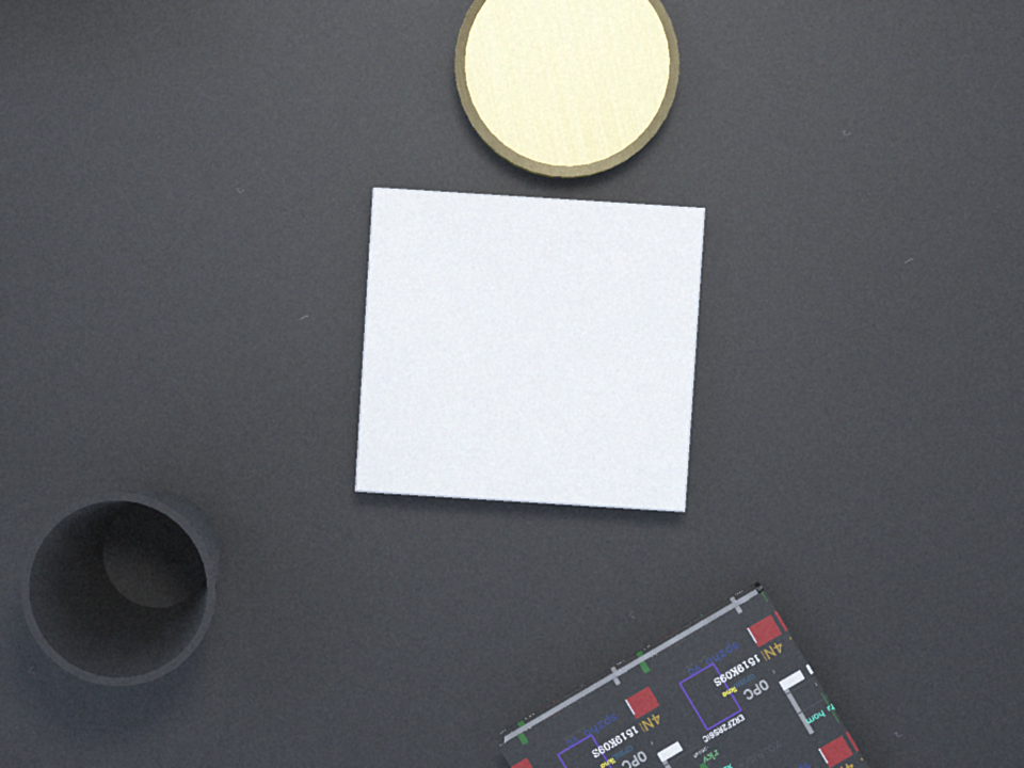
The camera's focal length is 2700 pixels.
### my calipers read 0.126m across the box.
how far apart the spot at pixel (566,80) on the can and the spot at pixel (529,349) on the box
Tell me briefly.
0.102m

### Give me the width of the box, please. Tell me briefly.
0.126m

